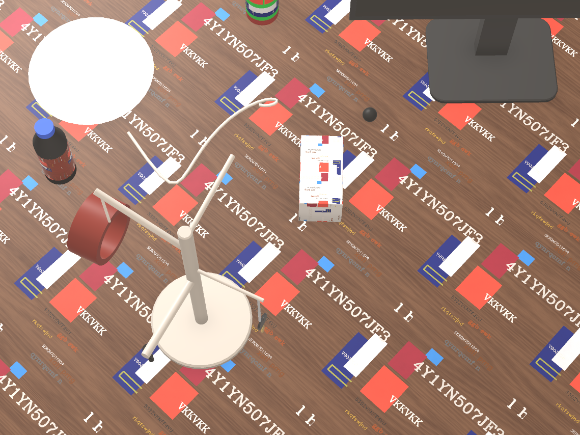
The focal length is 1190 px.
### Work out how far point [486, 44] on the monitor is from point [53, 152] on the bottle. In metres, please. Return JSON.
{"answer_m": 0.75}

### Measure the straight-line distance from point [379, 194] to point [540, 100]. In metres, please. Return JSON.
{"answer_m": 0.33}

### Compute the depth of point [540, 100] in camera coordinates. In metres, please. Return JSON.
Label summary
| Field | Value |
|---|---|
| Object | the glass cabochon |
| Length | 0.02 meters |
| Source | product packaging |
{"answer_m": 2.05}

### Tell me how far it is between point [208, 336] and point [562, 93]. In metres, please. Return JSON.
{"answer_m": 0.75}

